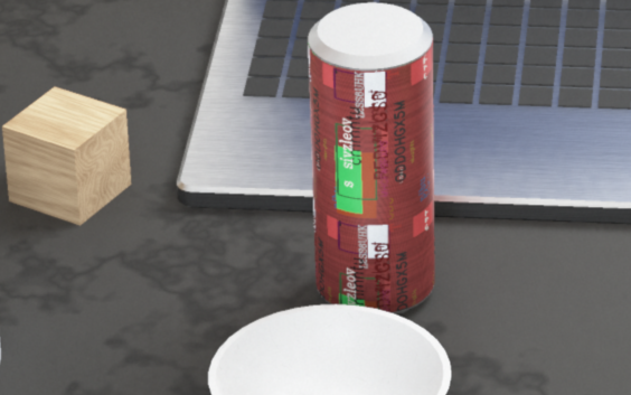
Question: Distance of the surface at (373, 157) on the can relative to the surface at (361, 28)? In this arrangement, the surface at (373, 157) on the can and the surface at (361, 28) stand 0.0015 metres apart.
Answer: 0.0015 metres can't be right. It looks like about 0.05 metres.

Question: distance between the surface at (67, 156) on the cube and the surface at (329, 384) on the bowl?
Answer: Approximately 0.18 metres.

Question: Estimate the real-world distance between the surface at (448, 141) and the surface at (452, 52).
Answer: The distance is about 0.08 metres.

